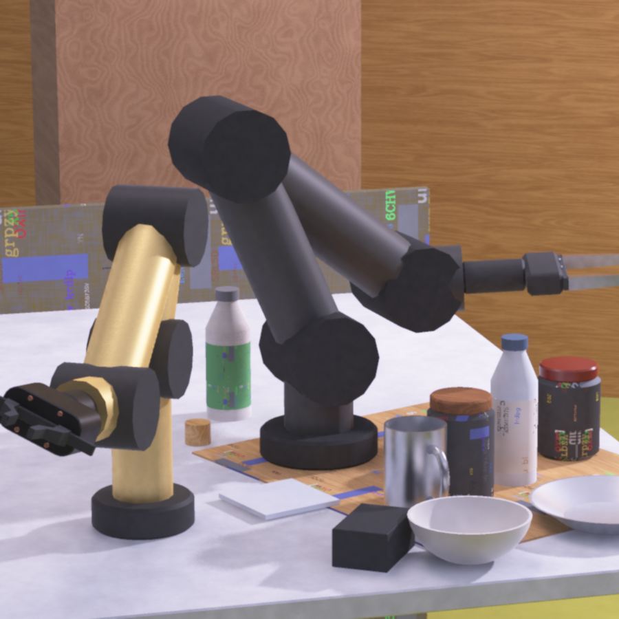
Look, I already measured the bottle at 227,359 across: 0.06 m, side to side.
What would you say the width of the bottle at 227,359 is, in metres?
Using the given value, 0.06 m.

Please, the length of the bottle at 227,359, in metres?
0.18 m.

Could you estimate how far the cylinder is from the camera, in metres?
3.42 m.

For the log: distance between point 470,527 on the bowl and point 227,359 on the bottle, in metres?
0.61 m

